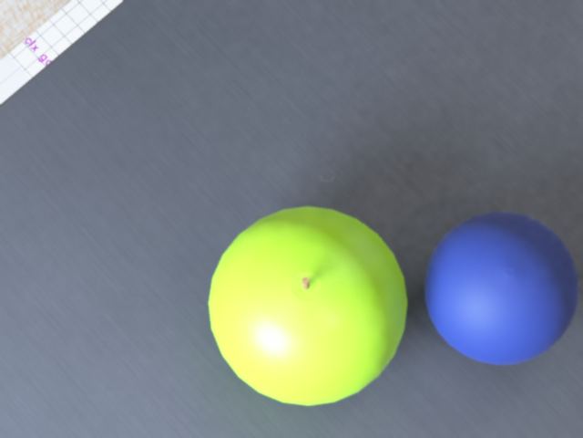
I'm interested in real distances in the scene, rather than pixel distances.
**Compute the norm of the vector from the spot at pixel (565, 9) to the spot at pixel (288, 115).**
123 mm

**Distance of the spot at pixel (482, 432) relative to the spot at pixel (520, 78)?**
145 mm

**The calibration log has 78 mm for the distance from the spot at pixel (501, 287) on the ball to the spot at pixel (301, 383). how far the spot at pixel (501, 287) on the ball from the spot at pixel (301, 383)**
78 mm

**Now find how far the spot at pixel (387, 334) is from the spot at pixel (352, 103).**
116 mm

